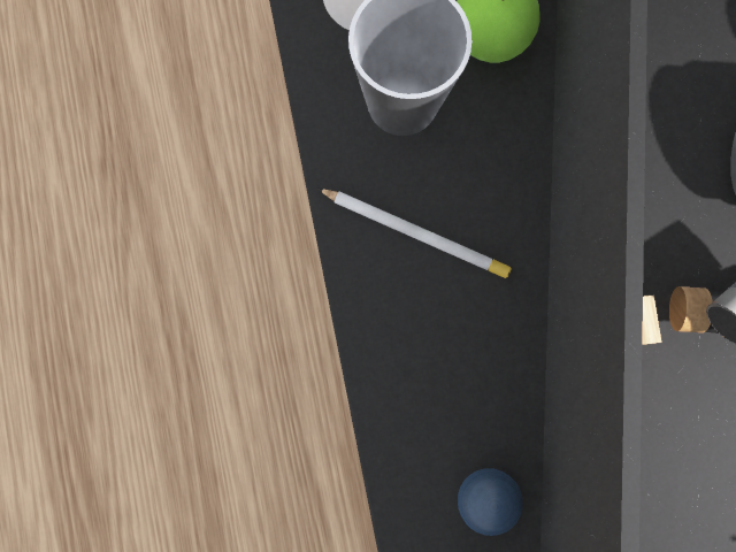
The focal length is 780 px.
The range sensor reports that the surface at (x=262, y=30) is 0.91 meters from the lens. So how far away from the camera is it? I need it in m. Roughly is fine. 0.91 meters
